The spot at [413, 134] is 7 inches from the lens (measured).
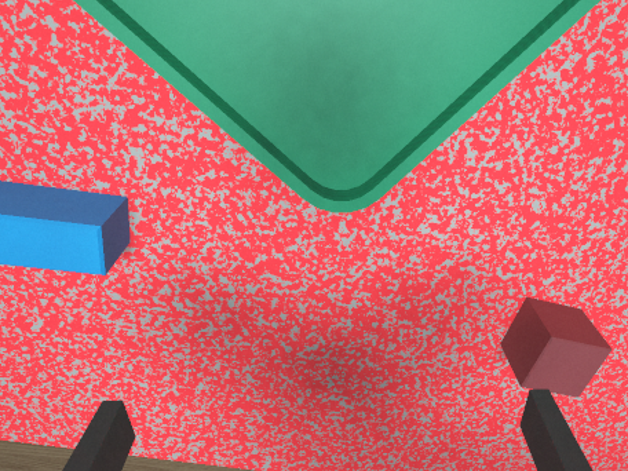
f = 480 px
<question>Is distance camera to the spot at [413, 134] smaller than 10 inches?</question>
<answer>yes</answer>
